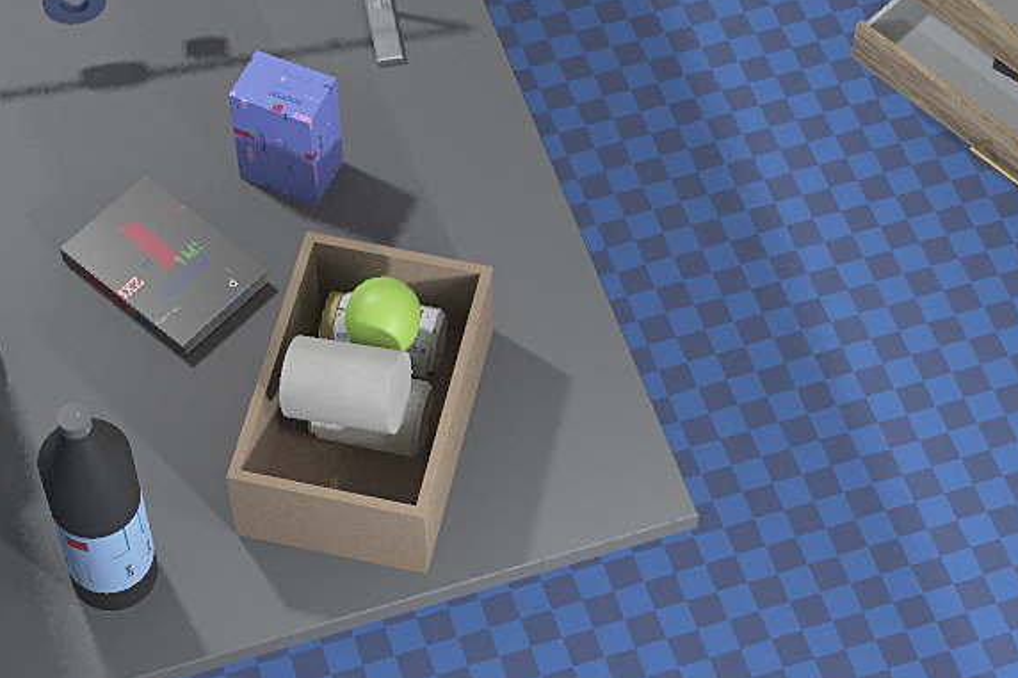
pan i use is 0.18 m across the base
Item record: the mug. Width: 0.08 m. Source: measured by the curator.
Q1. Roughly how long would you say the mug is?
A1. 0.13 m end to end.

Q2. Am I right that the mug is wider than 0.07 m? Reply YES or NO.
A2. YES

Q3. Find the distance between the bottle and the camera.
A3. That's 2.45 m.

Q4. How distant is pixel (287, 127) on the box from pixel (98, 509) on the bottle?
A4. Straight line: 0.54 m.

